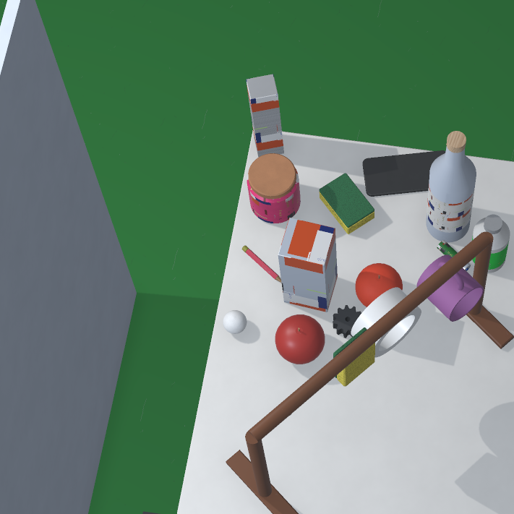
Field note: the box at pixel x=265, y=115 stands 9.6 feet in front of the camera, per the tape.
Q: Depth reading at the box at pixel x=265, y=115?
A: From what you told me, 9.6 feet.
